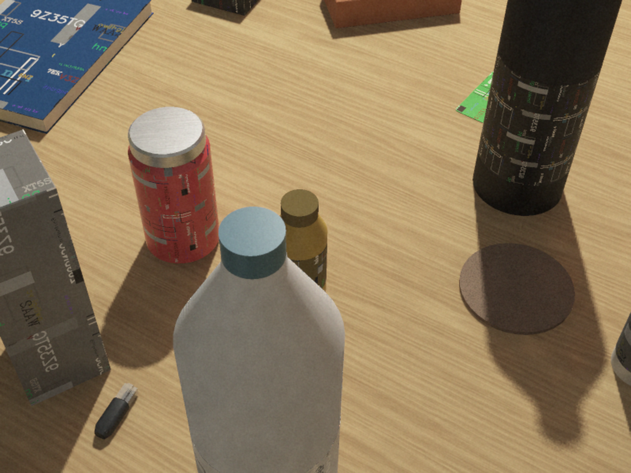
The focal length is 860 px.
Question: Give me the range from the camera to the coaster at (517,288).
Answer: Approximately 75.7 cm

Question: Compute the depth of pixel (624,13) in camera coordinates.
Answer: Approximately 105.2 cm

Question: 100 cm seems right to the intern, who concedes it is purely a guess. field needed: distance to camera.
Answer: Approximately 105.2 cm

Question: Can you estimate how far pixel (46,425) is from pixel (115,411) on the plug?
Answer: Approximately 5.6 cm

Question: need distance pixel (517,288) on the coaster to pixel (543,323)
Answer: Approximately 4.1 cm

